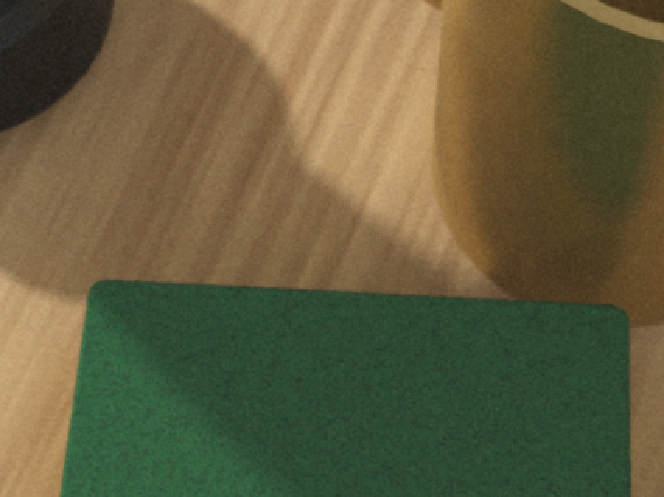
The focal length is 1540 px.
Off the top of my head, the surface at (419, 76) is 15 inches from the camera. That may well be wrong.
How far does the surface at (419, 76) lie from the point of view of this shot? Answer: 13.5 inches
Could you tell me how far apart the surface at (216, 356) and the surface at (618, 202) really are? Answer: 3 inches
